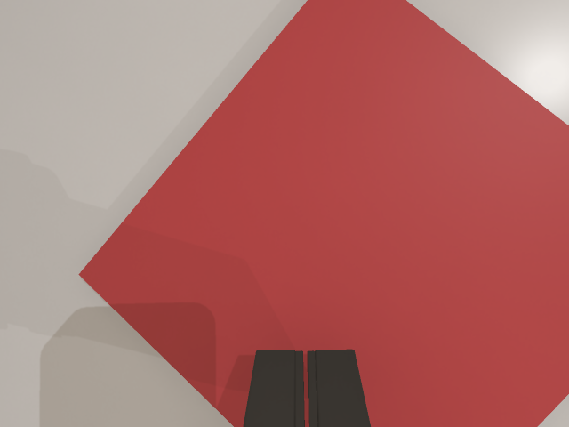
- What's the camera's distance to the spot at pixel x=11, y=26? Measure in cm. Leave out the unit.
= 12.5
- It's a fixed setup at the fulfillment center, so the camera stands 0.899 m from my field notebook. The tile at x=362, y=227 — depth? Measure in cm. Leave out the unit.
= 10.7
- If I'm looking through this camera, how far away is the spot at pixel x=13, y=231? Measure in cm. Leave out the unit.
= 12.3
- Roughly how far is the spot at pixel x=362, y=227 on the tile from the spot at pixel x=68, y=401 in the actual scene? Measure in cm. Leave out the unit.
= 8.9
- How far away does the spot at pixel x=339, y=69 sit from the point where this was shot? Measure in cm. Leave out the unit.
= 10.8
